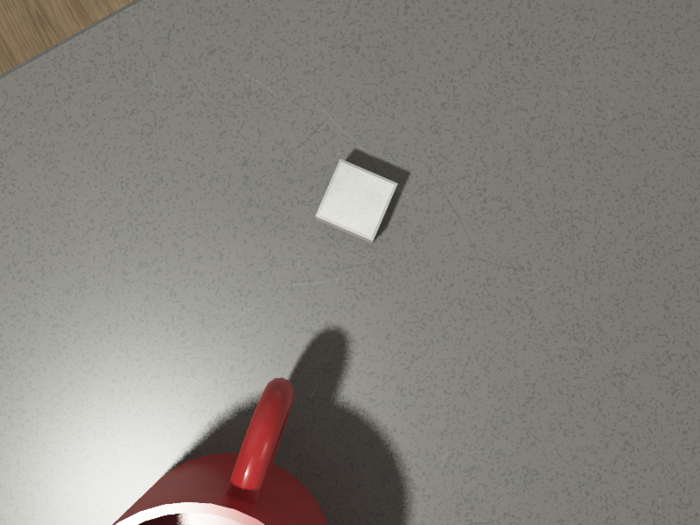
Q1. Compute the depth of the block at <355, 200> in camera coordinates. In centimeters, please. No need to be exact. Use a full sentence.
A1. The block at <355, 200> has a depth from the camera of 44 cm.

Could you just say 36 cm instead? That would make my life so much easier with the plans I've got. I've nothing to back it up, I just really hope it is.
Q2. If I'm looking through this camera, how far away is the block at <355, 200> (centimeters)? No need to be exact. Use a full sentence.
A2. Seen from the camera, the block at <355, 200> lies at a depth of 44 cm.

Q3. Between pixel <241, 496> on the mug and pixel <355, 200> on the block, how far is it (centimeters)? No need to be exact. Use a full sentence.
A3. A straight line from pixel <355, 200> on the block to pixel <241, 496> on the mug would be 13 cm long.

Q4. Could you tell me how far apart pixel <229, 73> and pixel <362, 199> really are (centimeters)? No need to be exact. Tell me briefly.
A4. Pixel <229, 73> and pixel <362, 199> are 8 cm apart.

